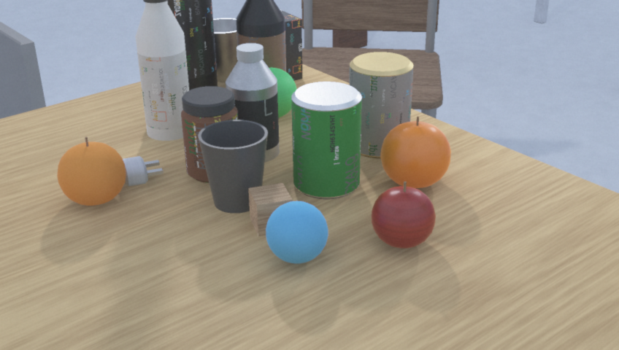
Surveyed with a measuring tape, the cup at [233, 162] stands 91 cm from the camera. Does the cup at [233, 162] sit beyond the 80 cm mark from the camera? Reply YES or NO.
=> YES
